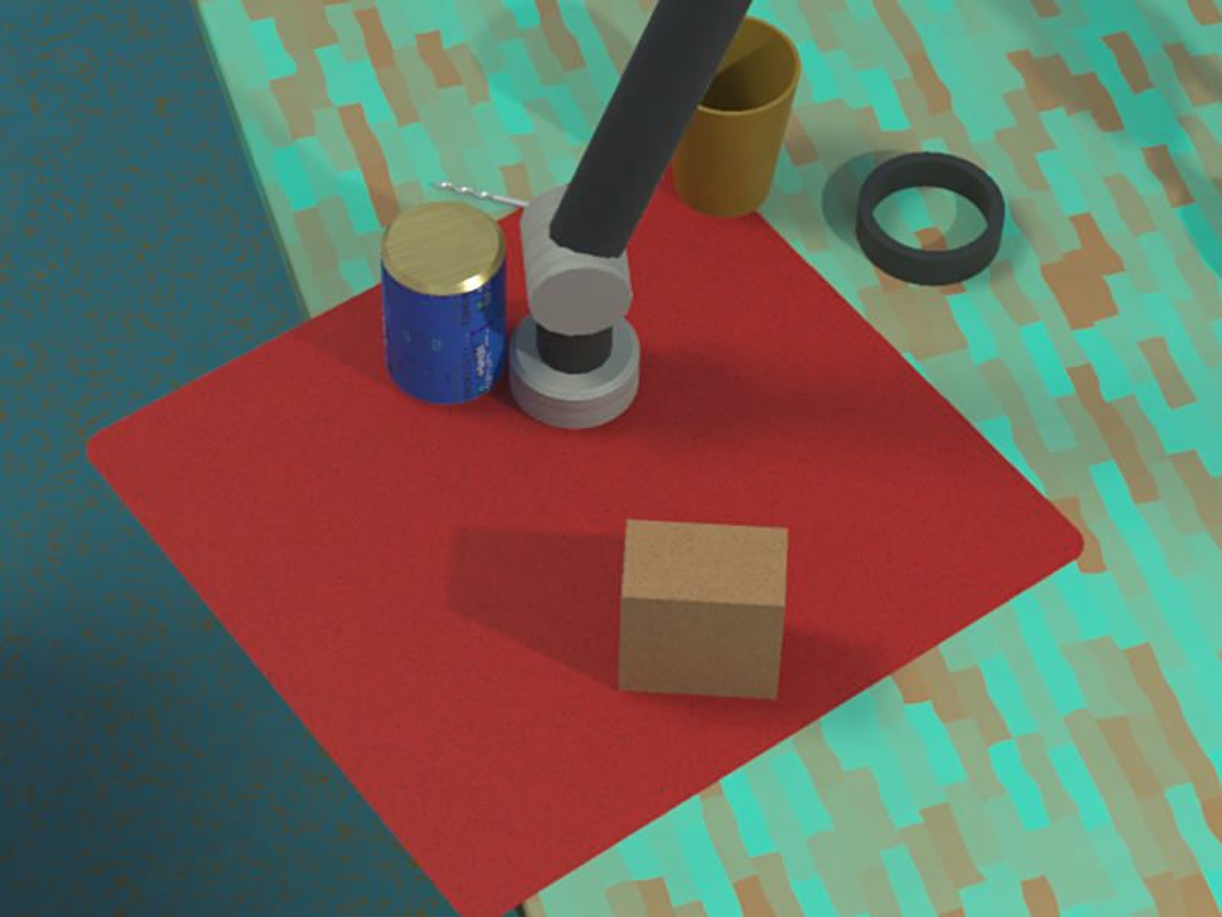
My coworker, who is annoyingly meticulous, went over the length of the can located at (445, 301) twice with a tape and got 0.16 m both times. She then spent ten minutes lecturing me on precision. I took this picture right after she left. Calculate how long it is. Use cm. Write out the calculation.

Actual size = 16.0 cm (your figure)
Answer: 16.0 cm
